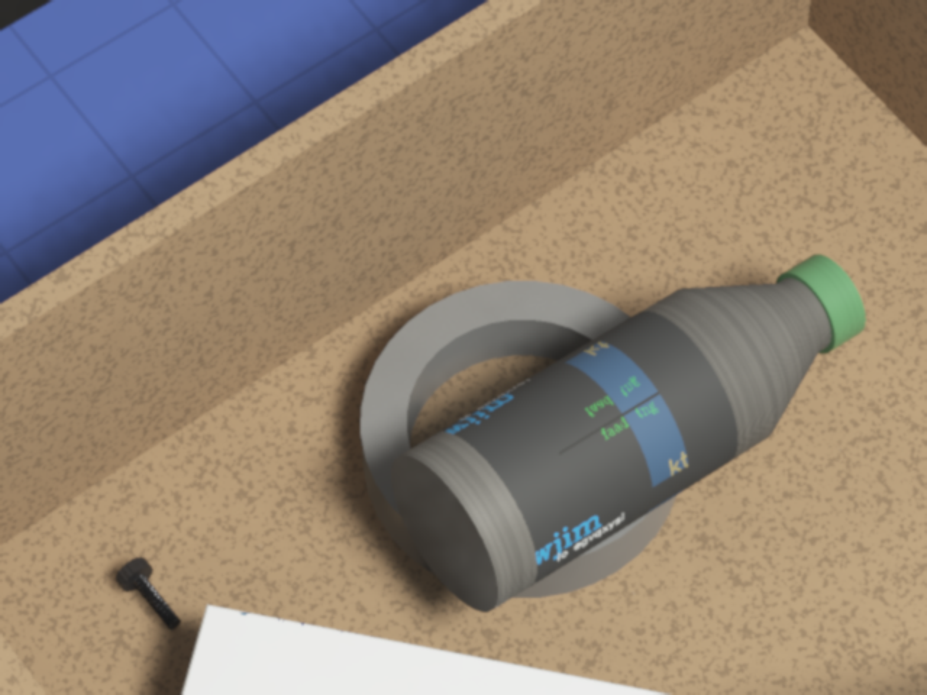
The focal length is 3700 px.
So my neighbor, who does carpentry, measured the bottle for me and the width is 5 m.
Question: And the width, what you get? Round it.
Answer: It looks closer to 5 centimetres, so I'd double-check that 5 m.

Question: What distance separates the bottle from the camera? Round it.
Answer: 114 centimetres.

